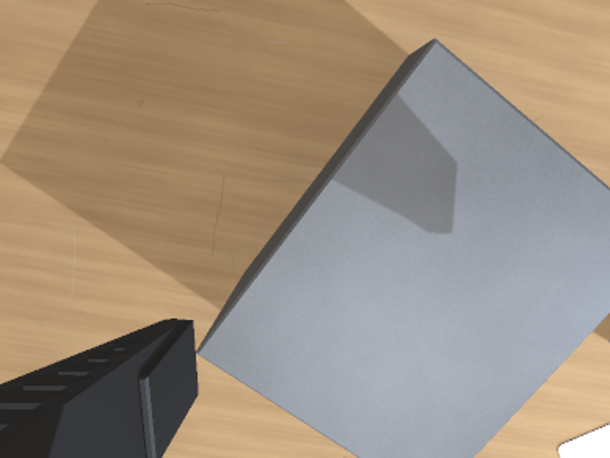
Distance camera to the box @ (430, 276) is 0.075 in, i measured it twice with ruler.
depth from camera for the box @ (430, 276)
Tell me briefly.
I think there's been a mix-up: it looks like 5.5 in, not 0.075 in.
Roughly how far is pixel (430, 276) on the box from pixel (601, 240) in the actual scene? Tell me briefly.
It's about 1.8 in.
